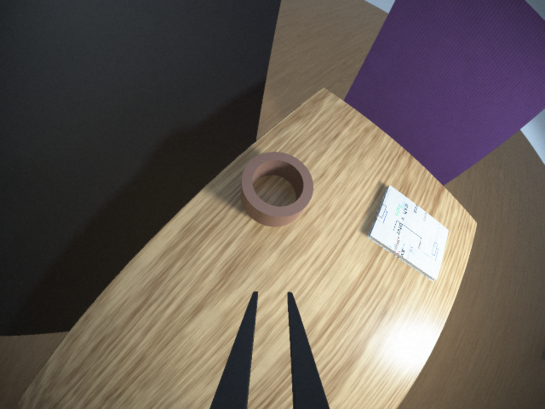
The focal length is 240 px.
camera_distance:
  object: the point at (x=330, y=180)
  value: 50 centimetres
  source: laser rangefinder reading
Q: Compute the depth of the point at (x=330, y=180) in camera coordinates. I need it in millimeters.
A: 500 mm.
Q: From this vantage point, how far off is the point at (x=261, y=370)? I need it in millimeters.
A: About 344 mm.
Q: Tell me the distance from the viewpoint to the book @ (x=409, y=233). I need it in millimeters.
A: About 465 mm.
